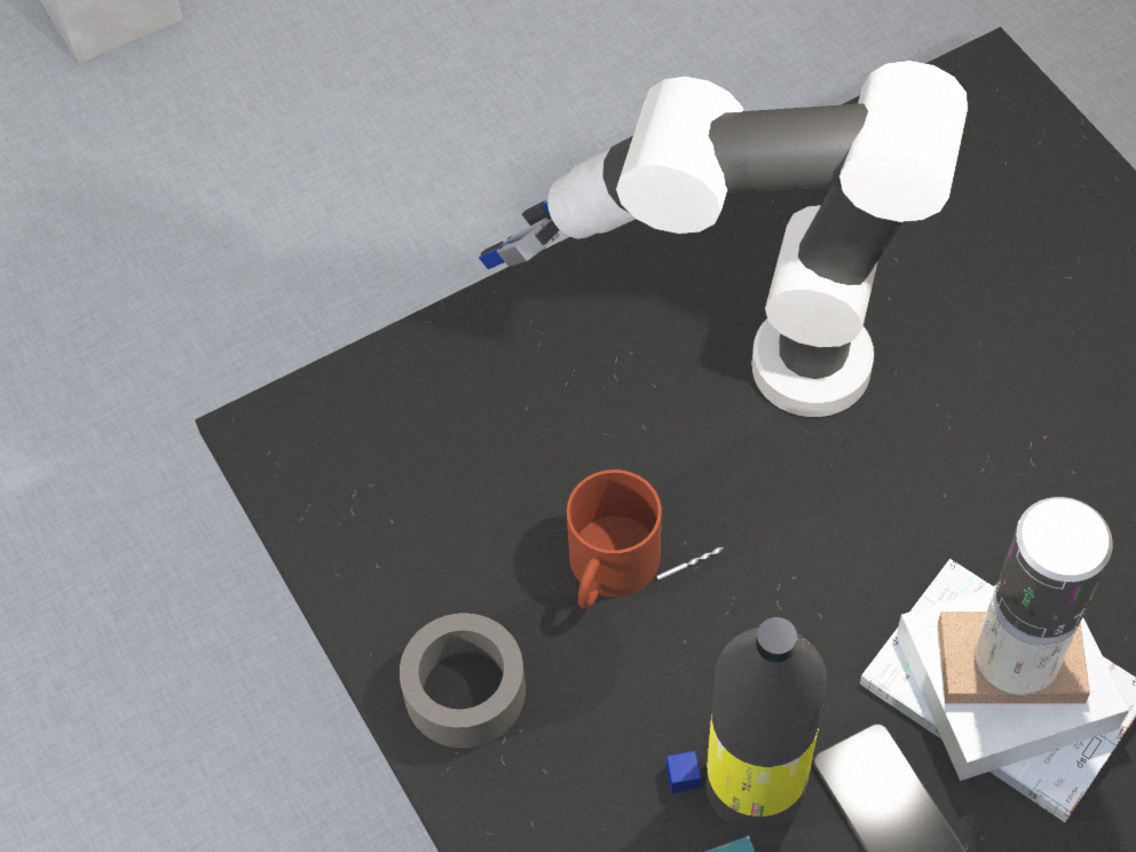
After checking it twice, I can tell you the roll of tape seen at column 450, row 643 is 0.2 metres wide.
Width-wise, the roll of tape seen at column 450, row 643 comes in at 0.2 metres.
